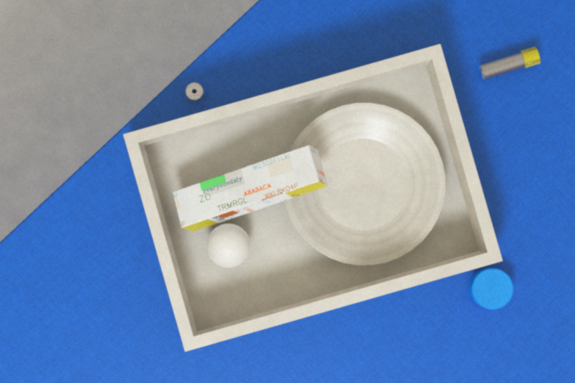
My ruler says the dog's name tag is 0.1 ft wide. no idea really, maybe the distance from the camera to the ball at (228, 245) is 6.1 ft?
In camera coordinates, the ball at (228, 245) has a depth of 5.4 ft.
